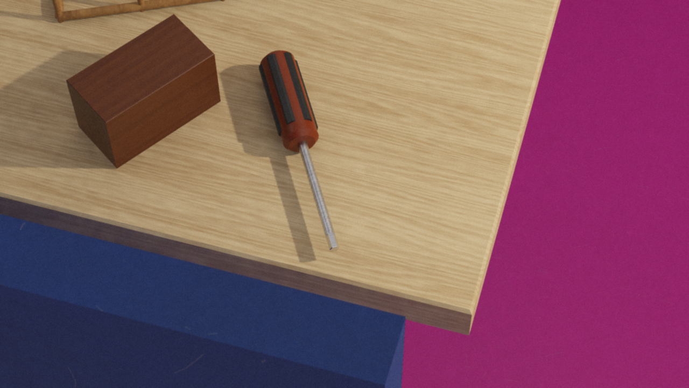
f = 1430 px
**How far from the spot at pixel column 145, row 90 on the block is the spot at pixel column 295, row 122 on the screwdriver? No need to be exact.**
approximately 9 centimetres

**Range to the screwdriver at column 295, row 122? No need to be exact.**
approximately 89 centimetres

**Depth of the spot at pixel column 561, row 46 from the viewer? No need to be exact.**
approximately 194 centimetres

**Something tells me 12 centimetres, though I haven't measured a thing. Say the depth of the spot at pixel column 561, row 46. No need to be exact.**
approximately 194 centimetres

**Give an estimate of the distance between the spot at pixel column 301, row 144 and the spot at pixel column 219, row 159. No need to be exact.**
approximately 5 centimetres

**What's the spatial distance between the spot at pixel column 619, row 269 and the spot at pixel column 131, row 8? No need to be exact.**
approximately 94 centimetres

